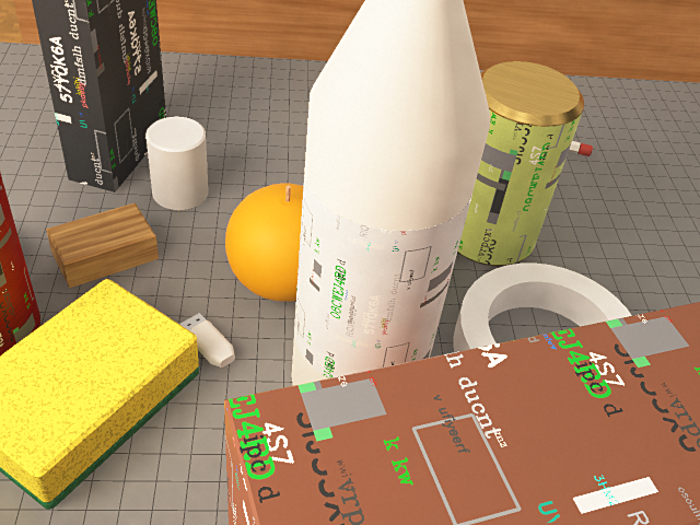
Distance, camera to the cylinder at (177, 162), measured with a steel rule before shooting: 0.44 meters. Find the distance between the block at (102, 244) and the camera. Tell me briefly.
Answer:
The camera is 0.414 meters from the block at (102, 244).
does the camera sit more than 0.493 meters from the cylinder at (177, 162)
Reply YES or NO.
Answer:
NO
